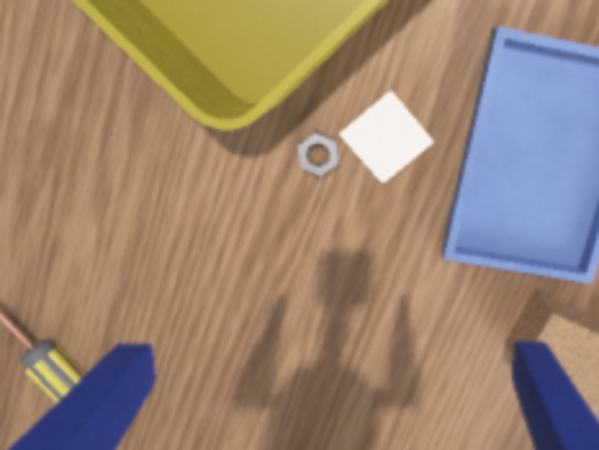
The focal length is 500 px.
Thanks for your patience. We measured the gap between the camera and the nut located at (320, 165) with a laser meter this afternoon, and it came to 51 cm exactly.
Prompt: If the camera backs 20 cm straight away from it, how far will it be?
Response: 71 cm

